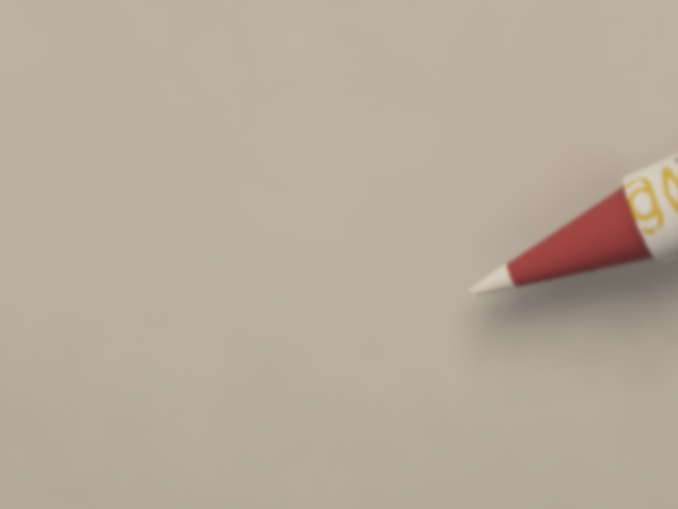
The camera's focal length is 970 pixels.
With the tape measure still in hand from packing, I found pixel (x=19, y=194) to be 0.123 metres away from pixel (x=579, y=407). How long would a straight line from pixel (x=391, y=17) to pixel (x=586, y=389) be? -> about 0.083 metres
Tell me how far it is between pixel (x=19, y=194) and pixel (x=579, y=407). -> 0.123 metres
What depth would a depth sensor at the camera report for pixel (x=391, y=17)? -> about 0.17 metres
